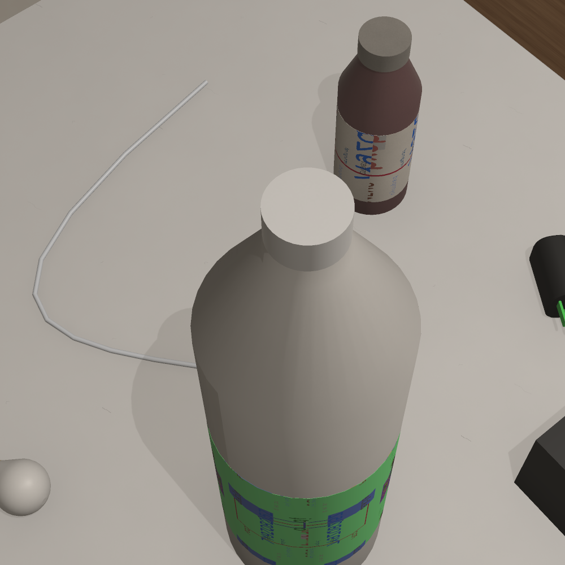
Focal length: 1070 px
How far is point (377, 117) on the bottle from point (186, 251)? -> Approx. 16 cm.
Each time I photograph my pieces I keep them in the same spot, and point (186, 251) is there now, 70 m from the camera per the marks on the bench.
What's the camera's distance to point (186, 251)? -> 70 m can't be right. It looks like about 70 cm.
